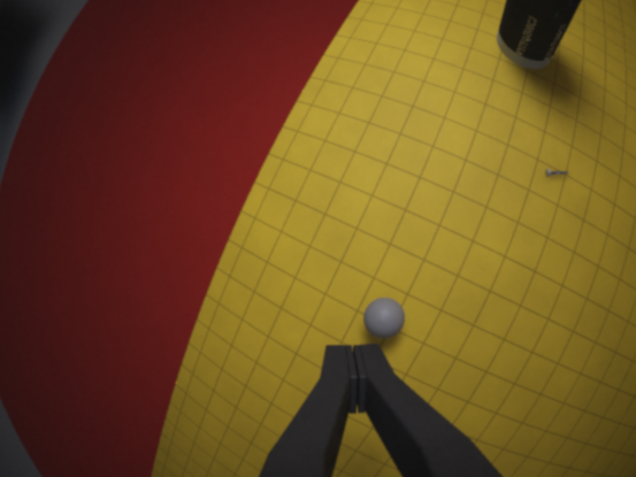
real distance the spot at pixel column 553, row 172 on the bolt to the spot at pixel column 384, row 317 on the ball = 201 millimetres
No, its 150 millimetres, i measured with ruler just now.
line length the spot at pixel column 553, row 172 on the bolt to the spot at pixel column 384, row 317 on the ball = 150 millimetres
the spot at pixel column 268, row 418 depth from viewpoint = 205 millimetres
